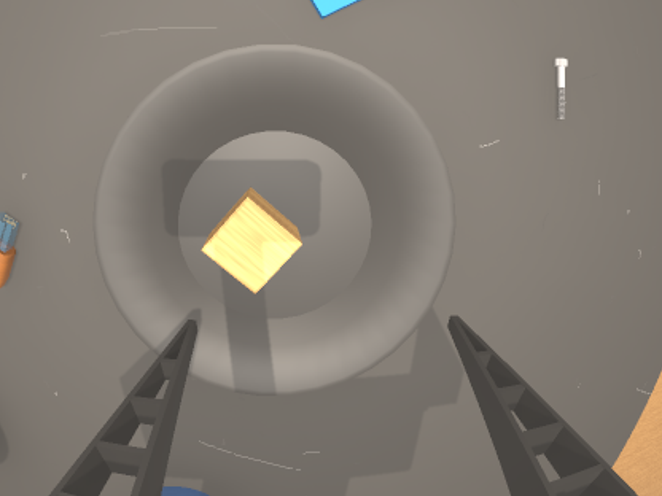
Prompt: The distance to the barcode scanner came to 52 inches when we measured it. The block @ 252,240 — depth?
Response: 5.5 inches

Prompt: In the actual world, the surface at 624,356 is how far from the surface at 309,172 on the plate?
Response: 10.5 inches

